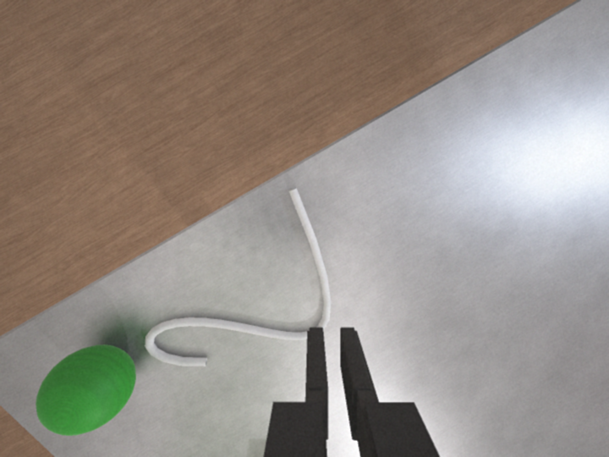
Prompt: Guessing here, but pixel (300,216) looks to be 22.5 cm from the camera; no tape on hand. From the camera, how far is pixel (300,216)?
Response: 21.6 cm

